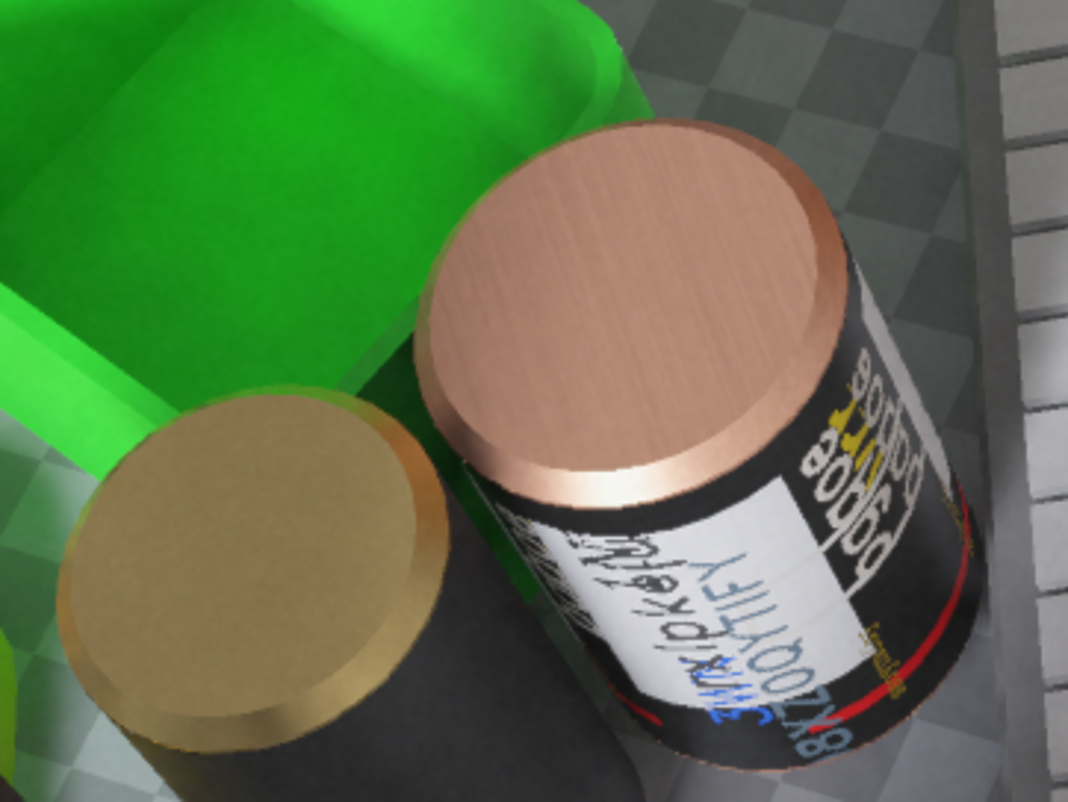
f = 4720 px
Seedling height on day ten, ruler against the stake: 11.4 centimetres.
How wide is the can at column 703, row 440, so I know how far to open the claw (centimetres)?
7.1 centimetres
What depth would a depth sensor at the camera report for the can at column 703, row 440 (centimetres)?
75.7 centimetres
